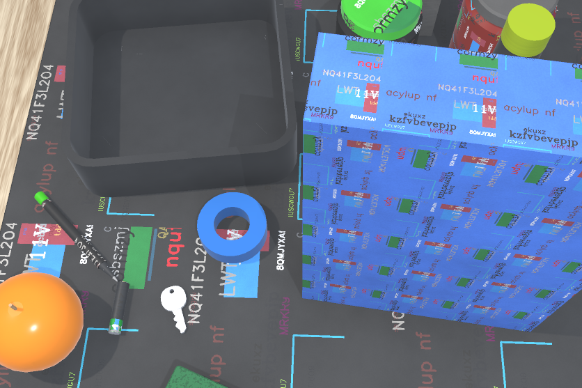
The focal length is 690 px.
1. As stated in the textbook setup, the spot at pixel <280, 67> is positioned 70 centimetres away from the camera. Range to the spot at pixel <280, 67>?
70 centimetres
